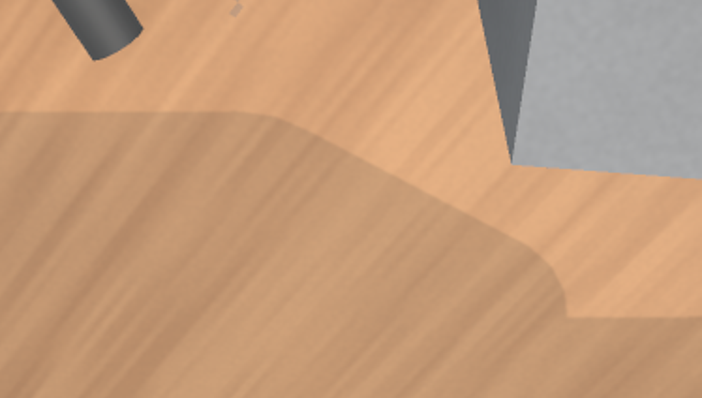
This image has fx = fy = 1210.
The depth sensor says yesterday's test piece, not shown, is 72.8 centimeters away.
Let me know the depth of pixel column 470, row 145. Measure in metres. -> 0.123
